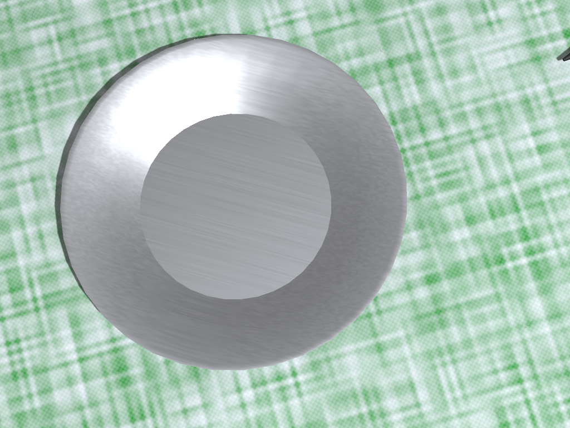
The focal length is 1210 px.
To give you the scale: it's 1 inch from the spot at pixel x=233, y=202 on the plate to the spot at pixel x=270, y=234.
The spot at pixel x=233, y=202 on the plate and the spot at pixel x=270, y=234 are 1 inch apart.
